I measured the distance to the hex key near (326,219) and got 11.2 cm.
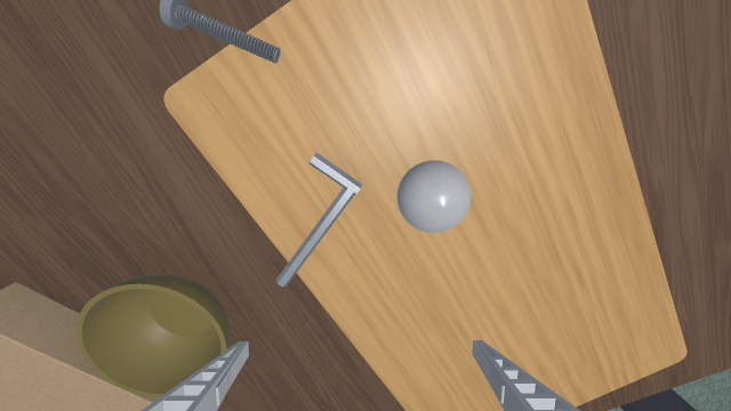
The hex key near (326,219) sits 11.2 cm from the camera.
